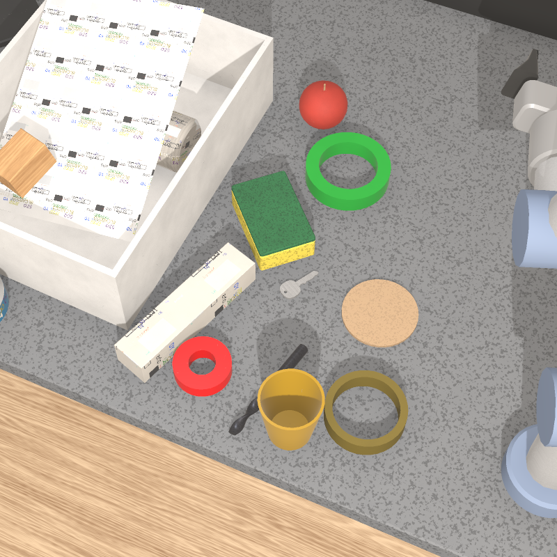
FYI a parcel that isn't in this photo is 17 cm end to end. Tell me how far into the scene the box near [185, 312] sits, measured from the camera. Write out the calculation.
Physical size ≈ 19.4 cm
Endpoints: (126, 366), (245, 255)
Size in the image = √((245 − 126)² + (366 − 255)²) = 163 px
Focal length ≈ 1030 px
Distance from the camera = focal length × physical size ÷ size in the image = 1030 × 19.4 ÷ 163 = 122.6 cm
